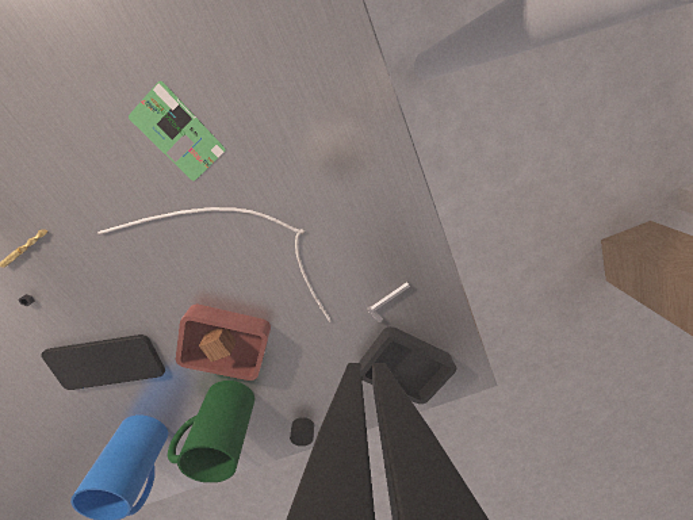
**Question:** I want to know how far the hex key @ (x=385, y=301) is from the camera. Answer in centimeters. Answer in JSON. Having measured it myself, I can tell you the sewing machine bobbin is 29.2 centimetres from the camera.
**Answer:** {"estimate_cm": 43.4}

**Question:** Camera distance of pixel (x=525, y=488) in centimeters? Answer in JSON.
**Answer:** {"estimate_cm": 221.4}

